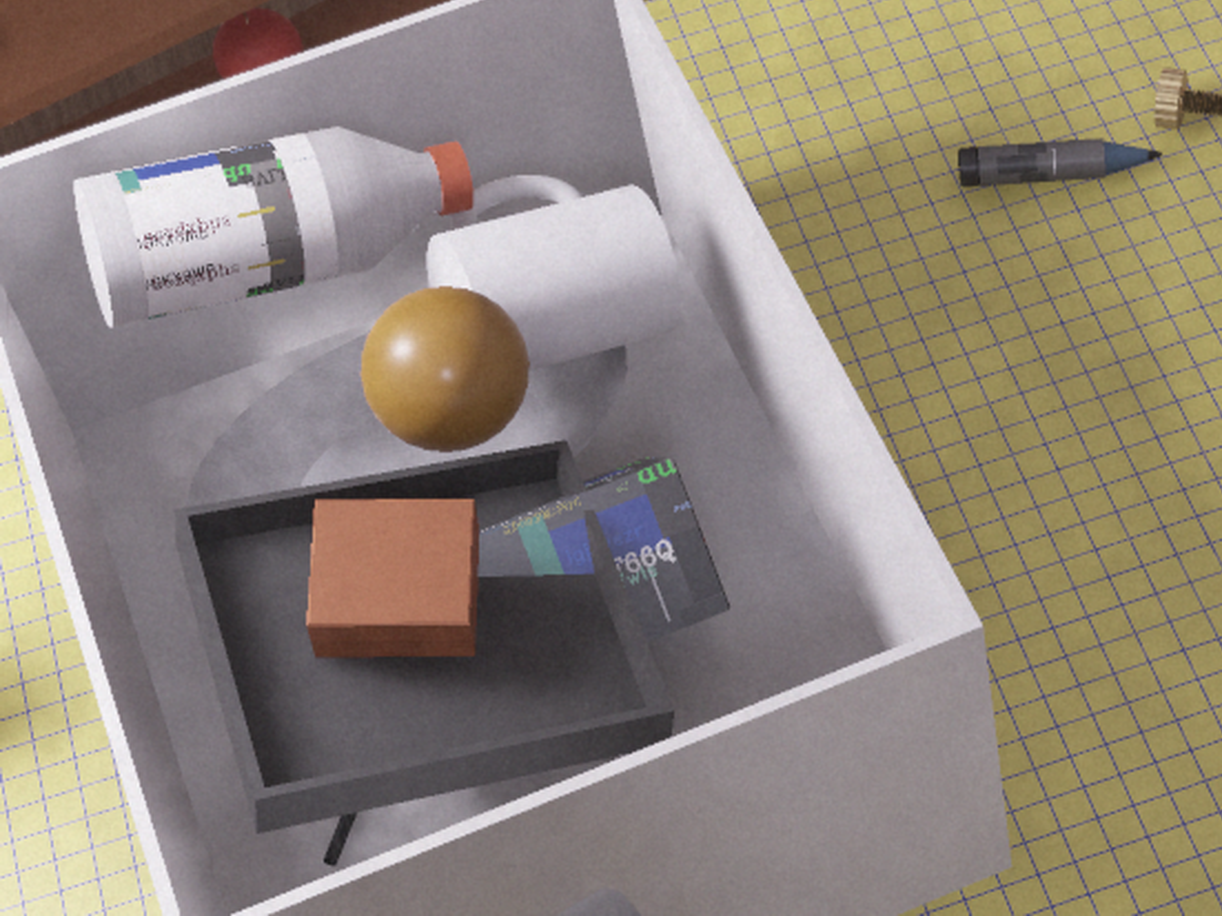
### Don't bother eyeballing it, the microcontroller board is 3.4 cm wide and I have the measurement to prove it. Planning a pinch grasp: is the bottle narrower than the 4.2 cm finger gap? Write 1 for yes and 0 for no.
0

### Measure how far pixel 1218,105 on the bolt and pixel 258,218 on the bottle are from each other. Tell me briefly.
Roughly 46.3 cm in a straight line.

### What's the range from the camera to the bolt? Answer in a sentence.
The depth is 147.1 cm.

